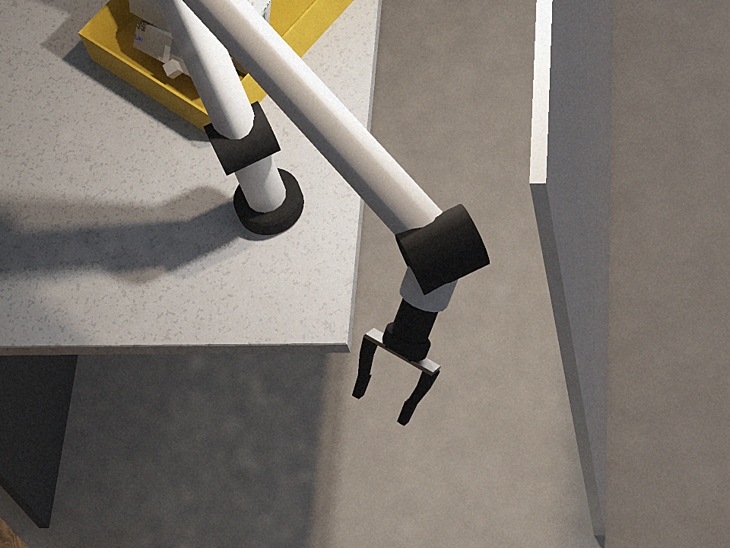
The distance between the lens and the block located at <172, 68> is 2.9 m.
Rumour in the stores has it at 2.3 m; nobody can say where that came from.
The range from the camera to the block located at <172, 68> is 2.9 m.
